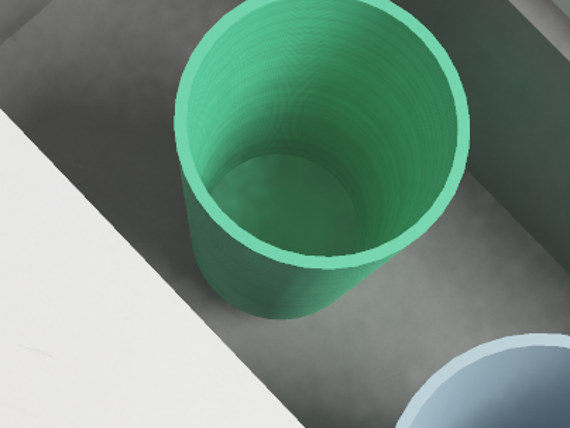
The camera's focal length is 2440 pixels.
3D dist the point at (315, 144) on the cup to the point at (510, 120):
64 mm.
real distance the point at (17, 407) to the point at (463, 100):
146 mm.
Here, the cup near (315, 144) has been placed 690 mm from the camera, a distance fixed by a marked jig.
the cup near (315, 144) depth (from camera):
690 mm.
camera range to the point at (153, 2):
713 mm.
